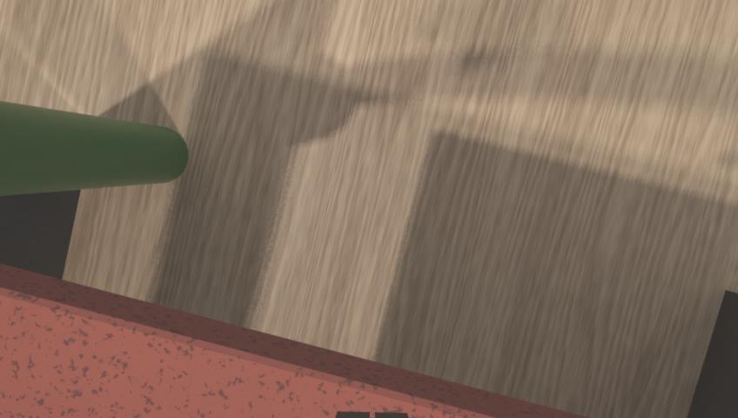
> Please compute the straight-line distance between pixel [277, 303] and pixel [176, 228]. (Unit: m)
Approximately 0.201 metres.
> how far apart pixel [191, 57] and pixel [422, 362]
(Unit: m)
I'd say 0.603 metres.
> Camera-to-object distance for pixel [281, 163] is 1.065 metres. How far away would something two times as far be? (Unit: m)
That would be 2.13 metres.
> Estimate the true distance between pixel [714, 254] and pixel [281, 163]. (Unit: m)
Straight line: 0.741 metres.
